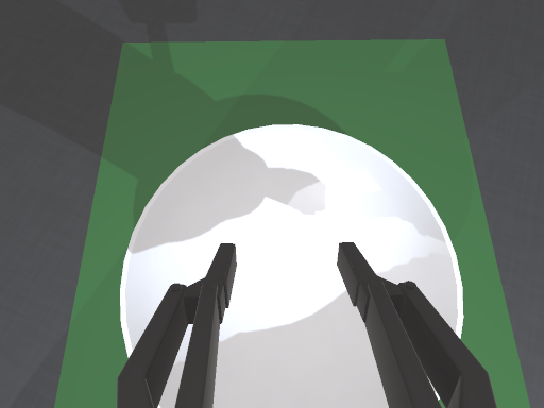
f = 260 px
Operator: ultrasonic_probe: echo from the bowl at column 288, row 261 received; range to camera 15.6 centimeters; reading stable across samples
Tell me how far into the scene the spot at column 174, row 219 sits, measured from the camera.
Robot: around 13.7 centimeters
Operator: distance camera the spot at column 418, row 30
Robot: around 20.7 centimeters
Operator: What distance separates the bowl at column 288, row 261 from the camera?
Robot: 15.6 centimeters
